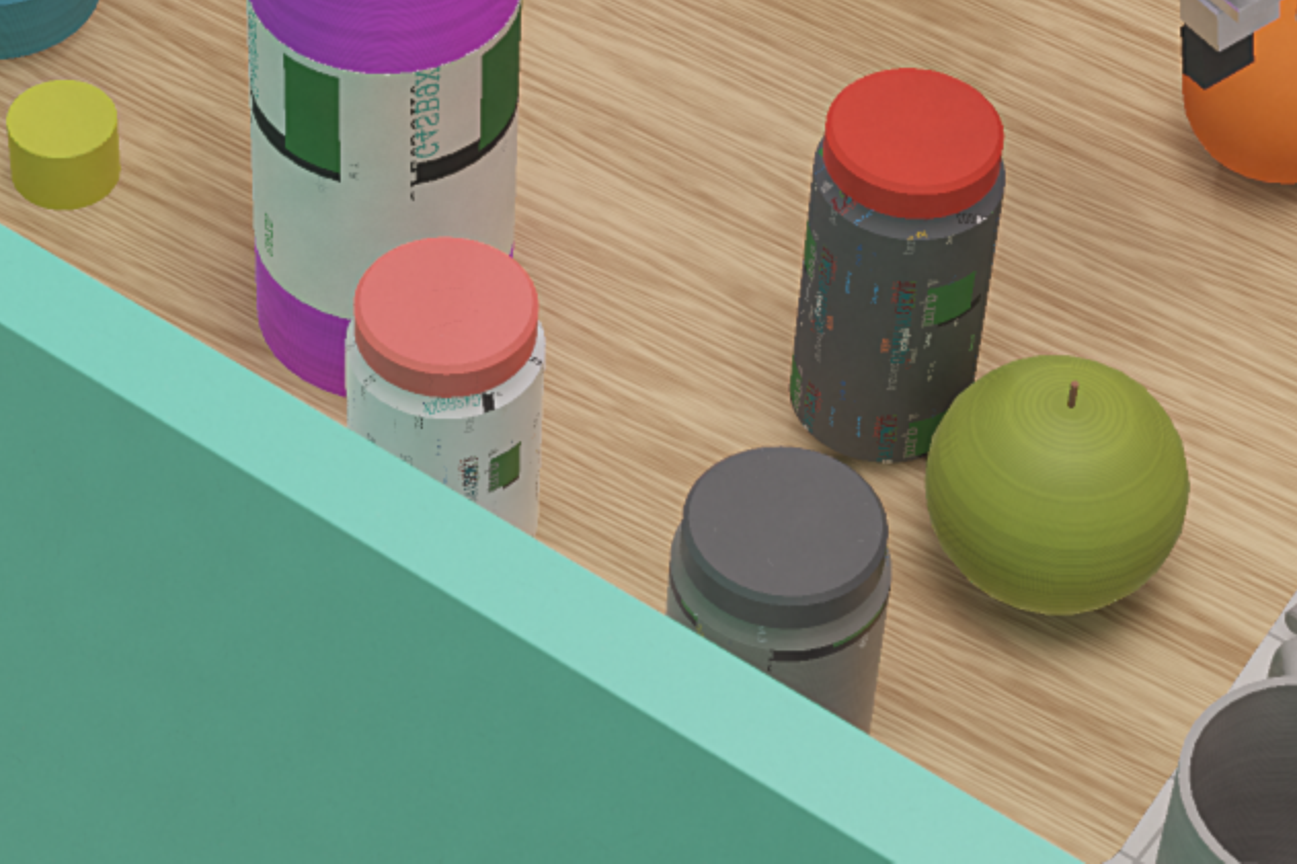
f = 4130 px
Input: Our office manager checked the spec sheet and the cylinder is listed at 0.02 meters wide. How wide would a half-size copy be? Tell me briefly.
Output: It works out to 0.01 meters.
